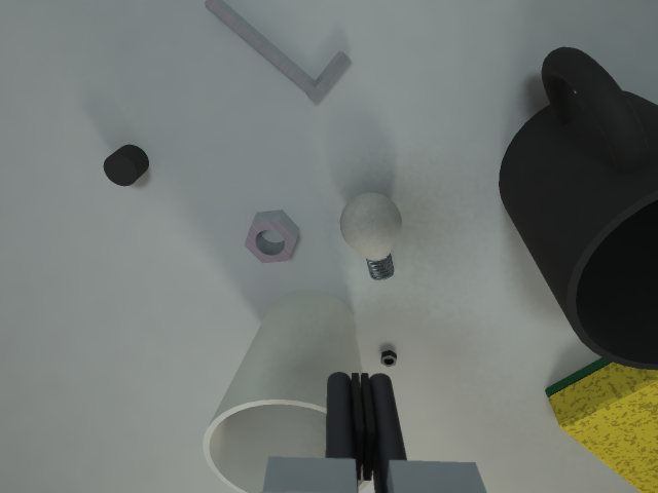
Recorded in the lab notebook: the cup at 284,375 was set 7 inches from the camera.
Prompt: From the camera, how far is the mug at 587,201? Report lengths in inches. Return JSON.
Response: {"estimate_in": 5.1}

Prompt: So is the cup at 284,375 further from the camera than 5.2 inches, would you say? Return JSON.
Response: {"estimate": true}

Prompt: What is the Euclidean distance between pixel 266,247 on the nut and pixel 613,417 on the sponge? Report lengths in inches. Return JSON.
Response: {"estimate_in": 7.7}

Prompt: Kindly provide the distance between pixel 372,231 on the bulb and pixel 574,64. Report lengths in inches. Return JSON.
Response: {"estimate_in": 3.6}

